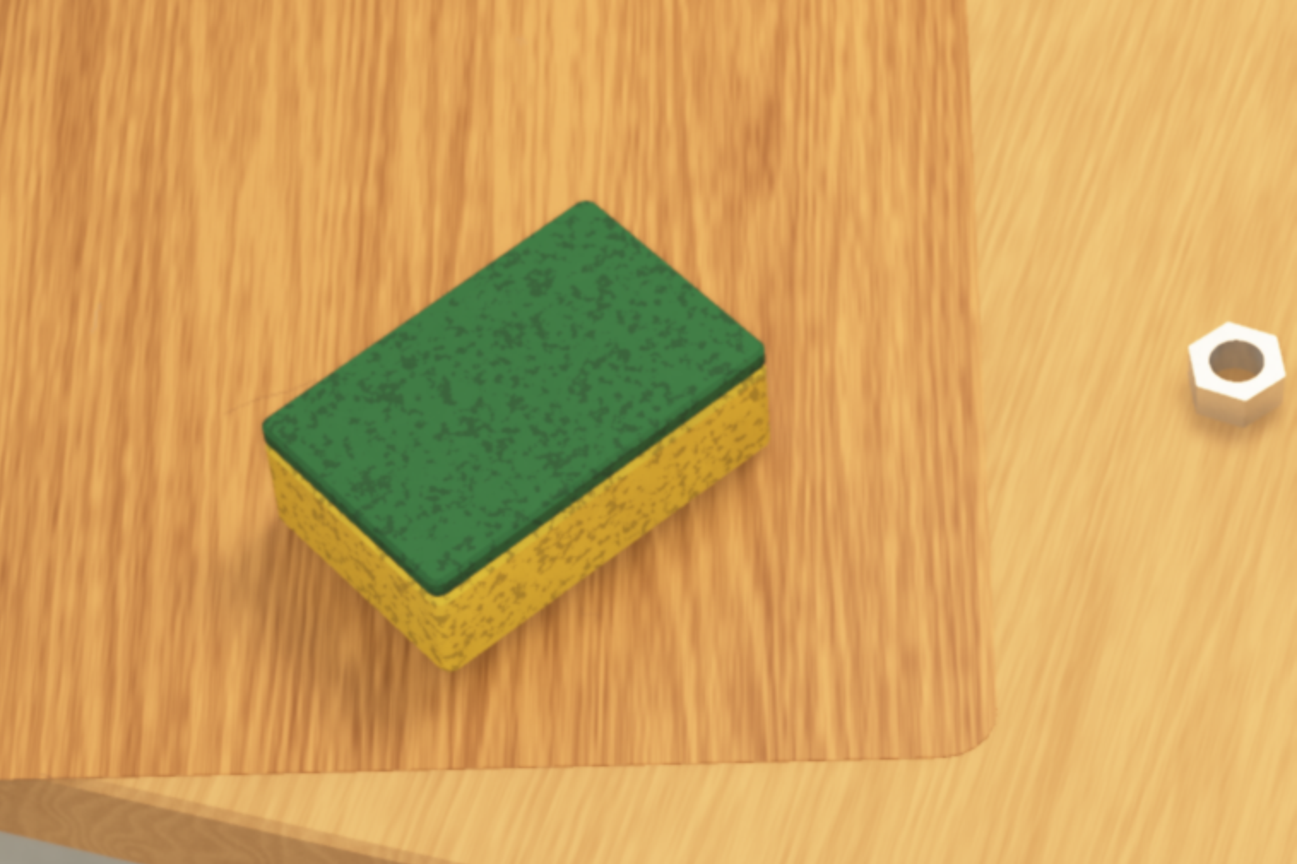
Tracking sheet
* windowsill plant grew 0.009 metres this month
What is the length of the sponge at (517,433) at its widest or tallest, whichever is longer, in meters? 0.101 metres end to end.
